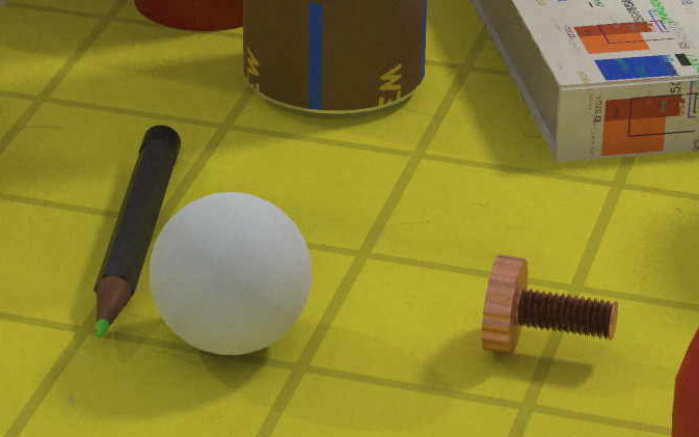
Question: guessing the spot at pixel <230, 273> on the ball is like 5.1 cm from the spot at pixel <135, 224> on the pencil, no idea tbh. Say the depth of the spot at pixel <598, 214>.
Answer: Seen from the camera, the spot at pixel <598, 214> lies at a depth of 71.7 cm.

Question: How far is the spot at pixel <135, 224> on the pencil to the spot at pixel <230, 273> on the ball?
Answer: Measured point to point, the spot at pixel <135, 224> on the pencil and the spot at pixel <230, 273> on the ball are 6.6 cm apart.

